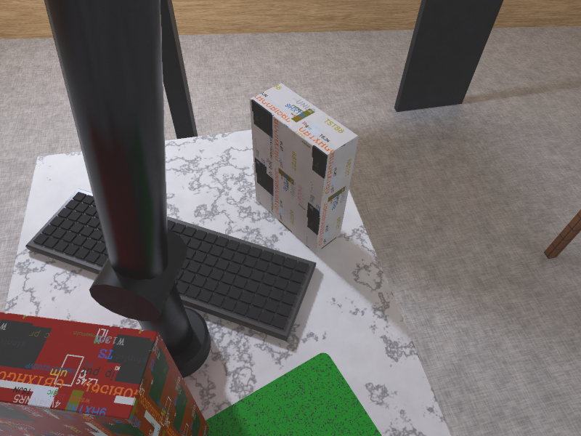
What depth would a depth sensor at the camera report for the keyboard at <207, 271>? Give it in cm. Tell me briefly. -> Depth: 63.3 centimeters.
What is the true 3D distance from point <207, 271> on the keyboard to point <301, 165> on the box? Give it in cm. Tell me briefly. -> Estimated: 21.5 centimeters.
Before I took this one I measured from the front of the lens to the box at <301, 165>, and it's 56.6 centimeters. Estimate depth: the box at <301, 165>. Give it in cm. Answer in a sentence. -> It's 56.6 centimeters.
